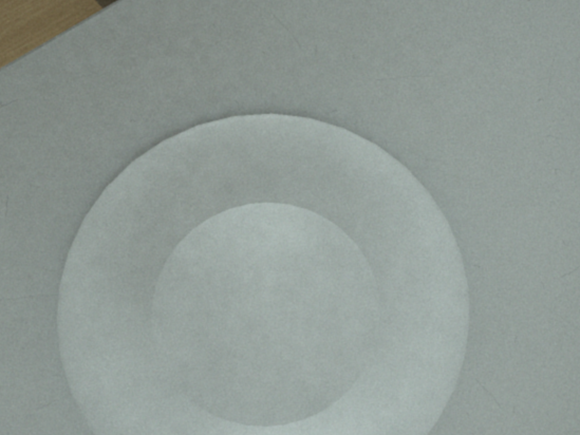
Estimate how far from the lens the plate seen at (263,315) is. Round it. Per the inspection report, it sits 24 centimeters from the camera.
24 centimeters
